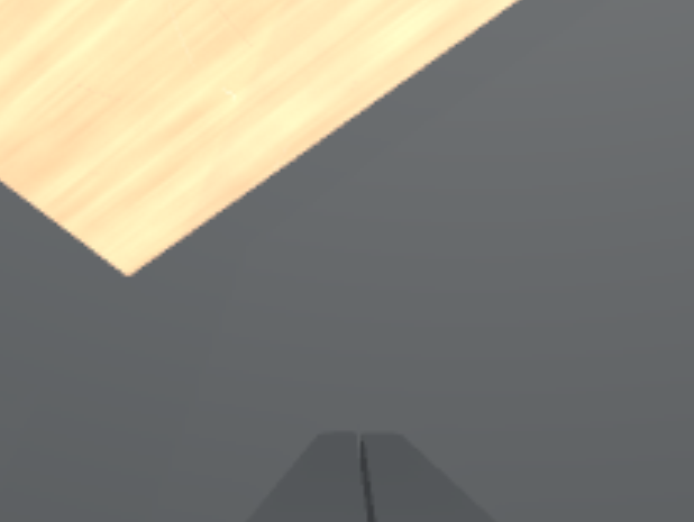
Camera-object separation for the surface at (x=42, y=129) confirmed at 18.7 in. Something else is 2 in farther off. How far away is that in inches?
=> That comes to 20.7 in.
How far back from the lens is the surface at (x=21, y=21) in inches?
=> Depth: 17.2 in.
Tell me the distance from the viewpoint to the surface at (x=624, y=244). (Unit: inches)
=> 56.6 in.
